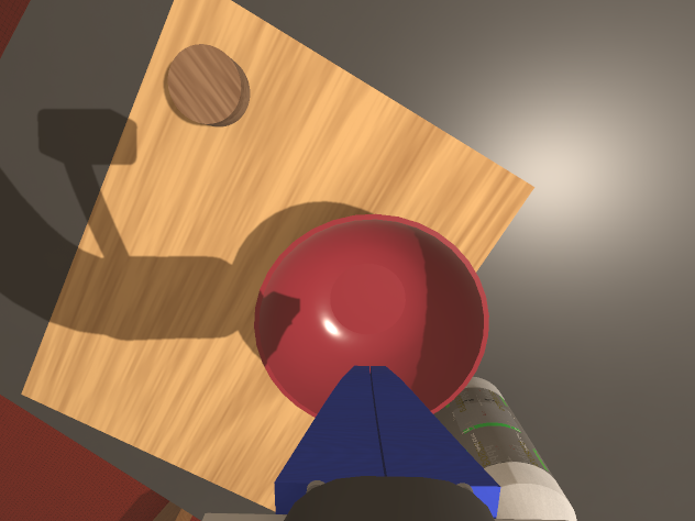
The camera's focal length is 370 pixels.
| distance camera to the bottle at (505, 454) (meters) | 0.218 |
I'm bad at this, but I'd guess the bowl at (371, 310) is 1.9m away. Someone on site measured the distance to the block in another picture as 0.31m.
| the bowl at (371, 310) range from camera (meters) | 0.28 |
